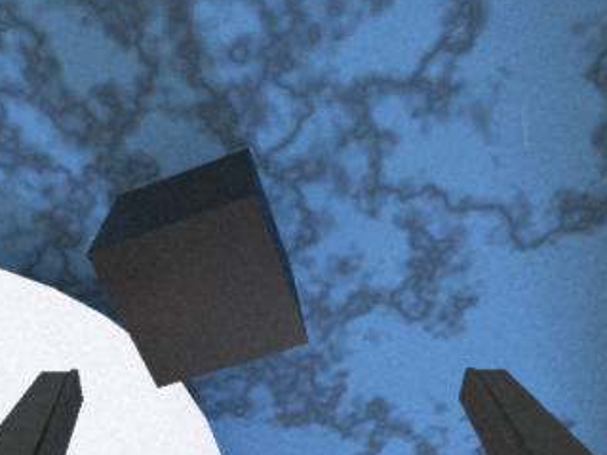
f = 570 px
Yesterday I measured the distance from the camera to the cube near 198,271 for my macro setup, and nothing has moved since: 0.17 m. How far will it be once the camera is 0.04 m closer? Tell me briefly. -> It works out to 0.13 m.
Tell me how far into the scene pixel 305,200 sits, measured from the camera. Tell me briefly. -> Depth: 0.224 m.
